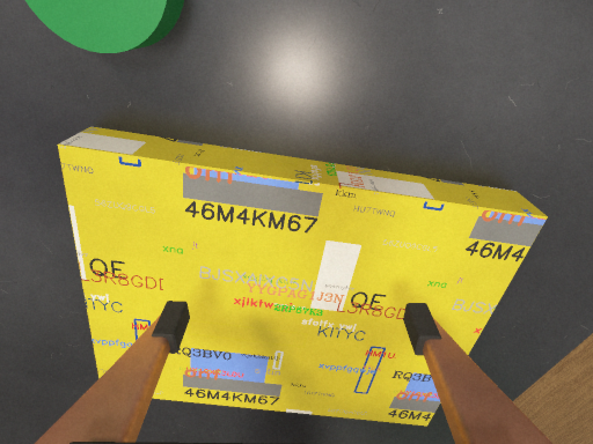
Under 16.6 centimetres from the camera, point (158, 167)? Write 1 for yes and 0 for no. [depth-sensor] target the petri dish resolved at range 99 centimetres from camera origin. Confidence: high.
1.
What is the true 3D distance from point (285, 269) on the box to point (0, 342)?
Around 20.2 centimetres.
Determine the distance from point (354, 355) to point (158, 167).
Around 13.7 centimetres.
